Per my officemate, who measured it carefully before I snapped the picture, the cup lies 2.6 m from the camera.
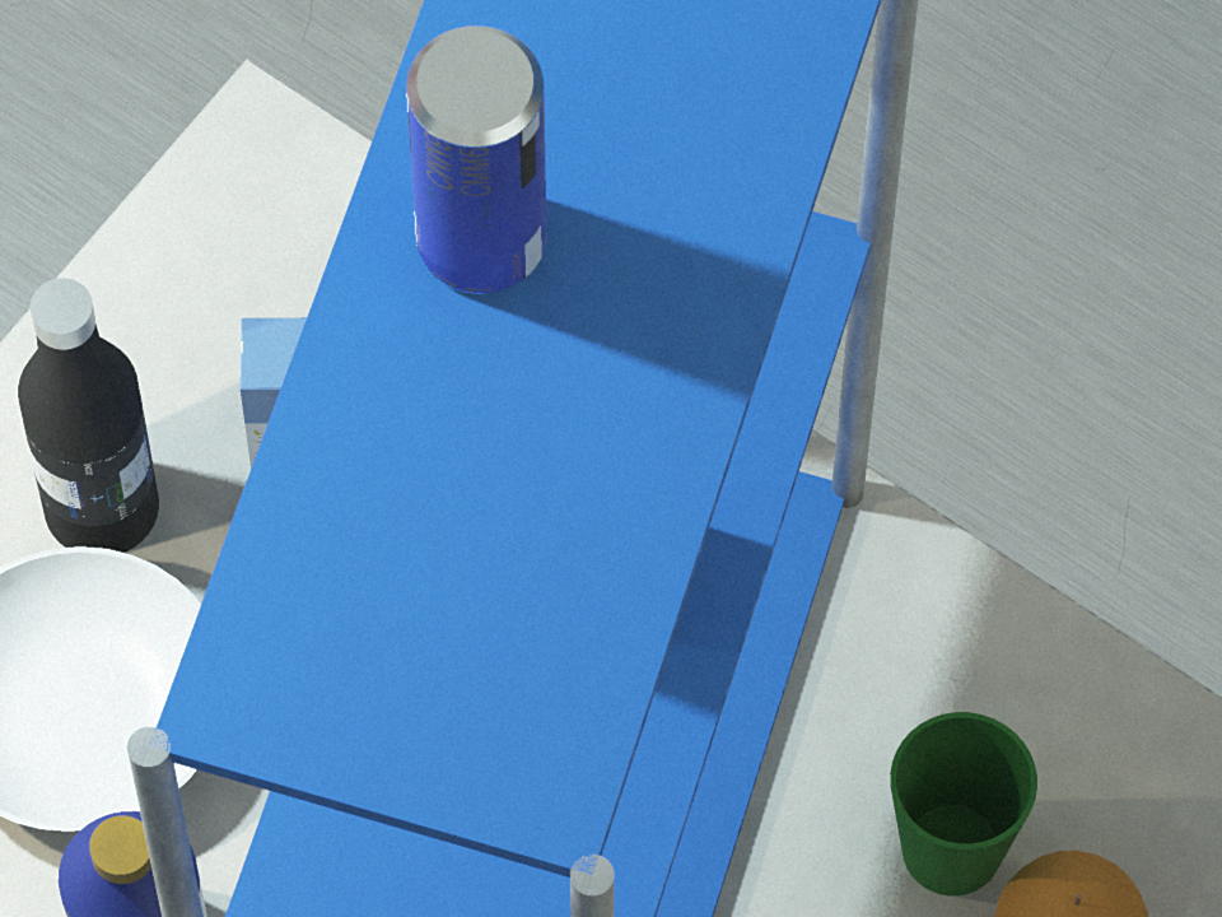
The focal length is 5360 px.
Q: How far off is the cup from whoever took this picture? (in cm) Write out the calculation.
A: Distance from the camera ≈ 260.0 cm (from the question)
So the depth is 260.0 cm.
